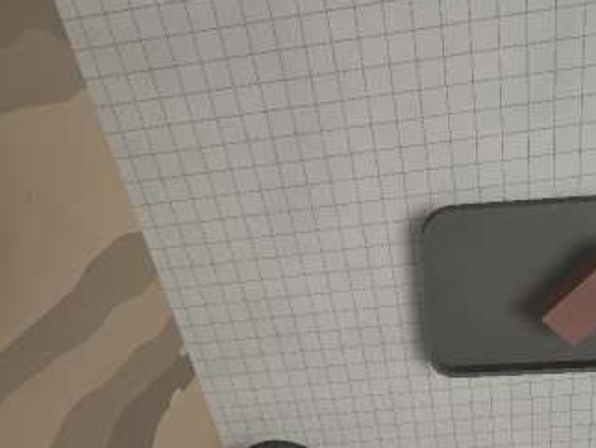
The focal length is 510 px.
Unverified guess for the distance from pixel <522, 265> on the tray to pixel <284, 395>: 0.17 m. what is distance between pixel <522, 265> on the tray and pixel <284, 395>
Going straight from pixel <522, 265> on the tray to pixel <284, 395> covers 0.219 m.

